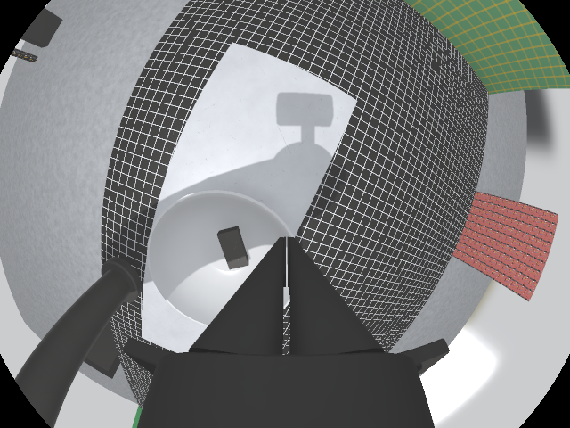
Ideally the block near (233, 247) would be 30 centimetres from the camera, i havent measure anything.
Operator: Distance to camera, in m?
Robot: Close to 0.264 m.
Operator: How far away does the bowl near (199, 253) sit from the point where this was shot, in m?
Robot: Maybe 0.274 m.
